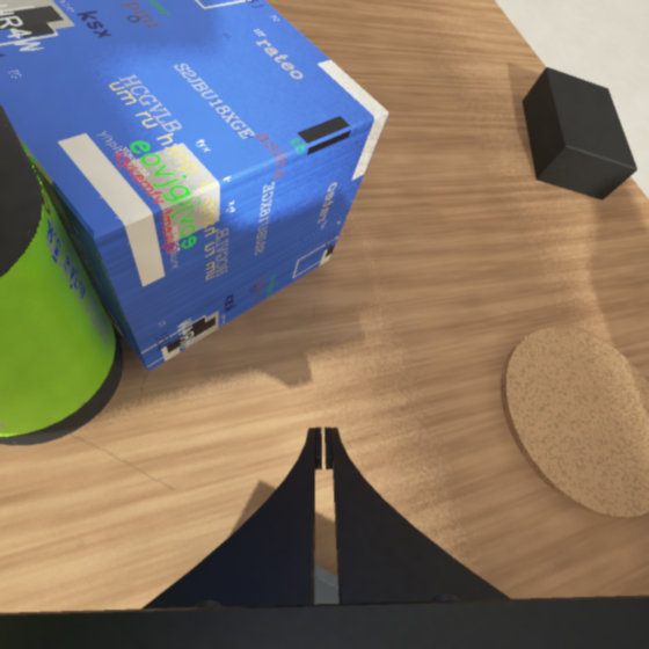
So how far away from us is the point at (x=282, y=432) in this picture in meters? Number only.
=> 0.152
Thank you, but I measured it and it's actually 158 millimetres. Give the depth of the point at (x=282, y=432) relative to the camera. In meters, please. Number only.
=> 0.158
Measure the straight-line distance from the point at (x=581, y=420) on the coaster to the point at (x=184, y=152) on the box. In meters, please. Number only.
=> 0.198
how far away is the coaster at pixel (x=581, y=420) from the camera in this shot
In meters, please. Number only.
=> 0.188
